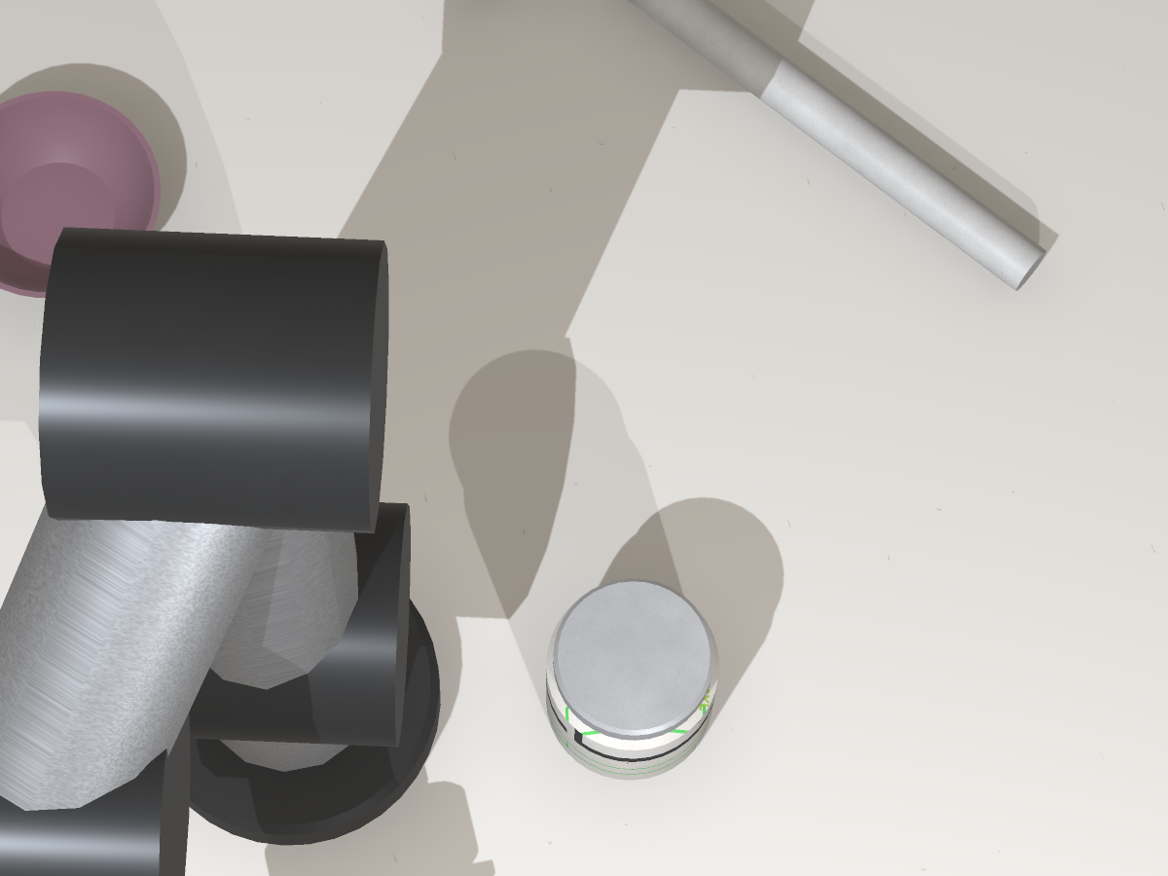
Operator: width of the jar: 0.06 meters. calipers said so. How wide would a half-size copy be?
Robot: 0.03 meters
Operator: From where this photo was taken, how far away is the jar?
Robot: approximately 1.29 meters
